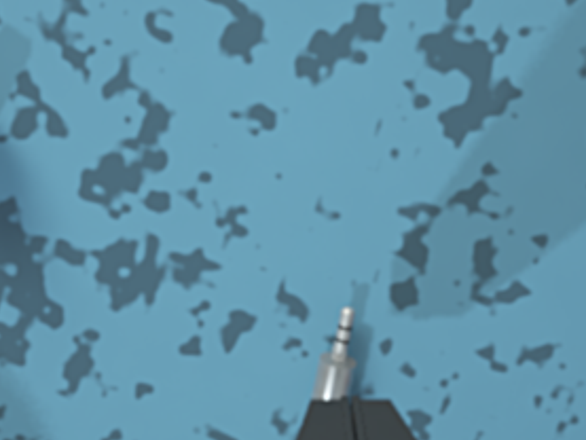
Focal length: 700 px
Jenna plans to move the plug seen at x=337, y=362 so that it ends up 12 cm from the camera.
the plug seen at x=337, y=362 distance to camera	18 cm
